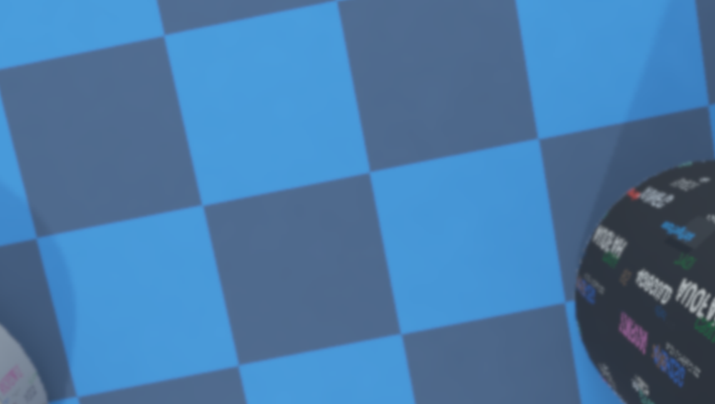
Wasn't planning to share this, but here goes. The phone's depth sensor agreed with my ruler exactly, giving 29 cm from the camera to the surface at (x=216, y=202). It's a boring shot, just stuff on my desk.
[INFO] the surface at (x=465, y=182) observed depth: 29.1 cm
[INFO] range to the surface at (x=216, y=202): 29 cm
